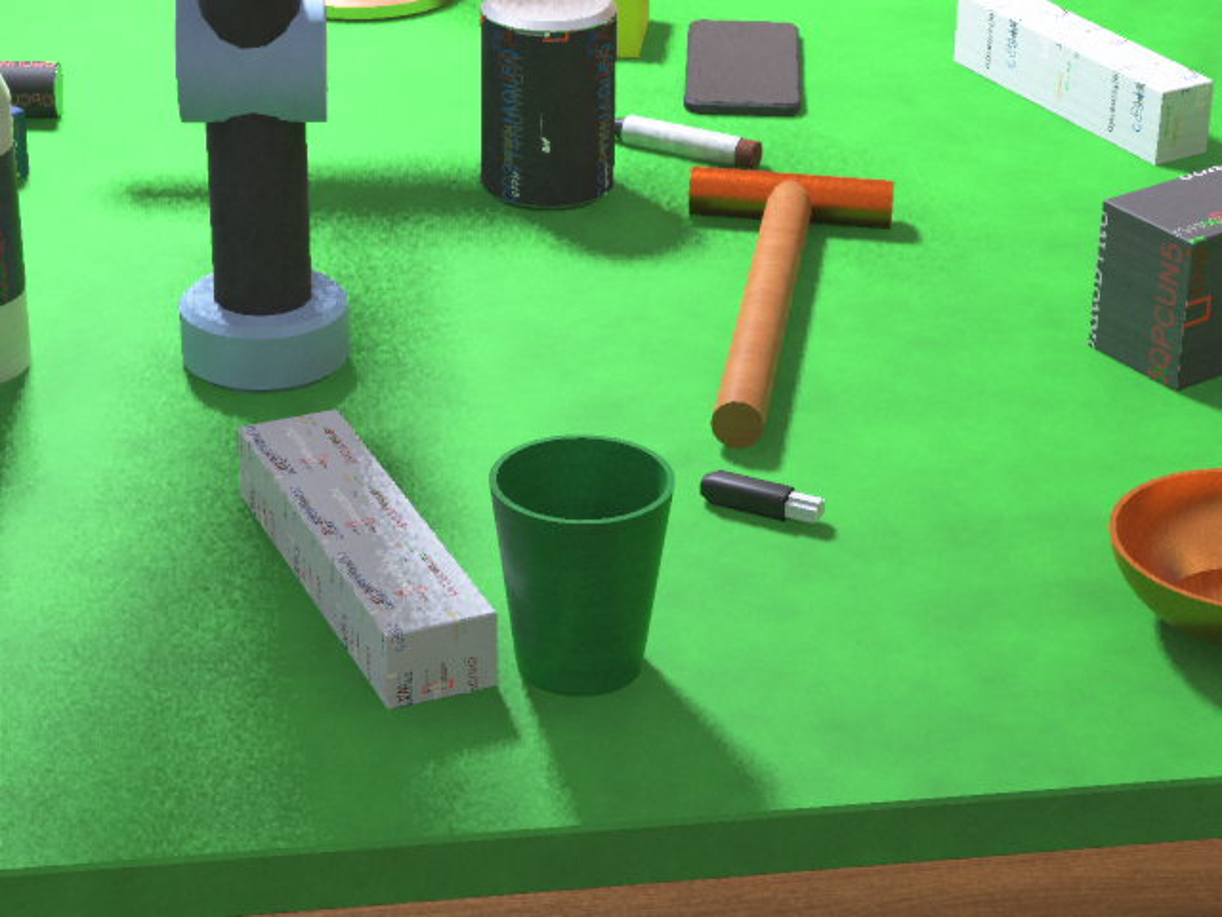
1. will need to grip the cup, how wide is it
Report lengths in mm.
about 64 millimetres
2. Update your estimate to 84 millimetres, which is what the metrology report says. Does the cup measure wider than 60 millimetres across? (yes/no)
yes
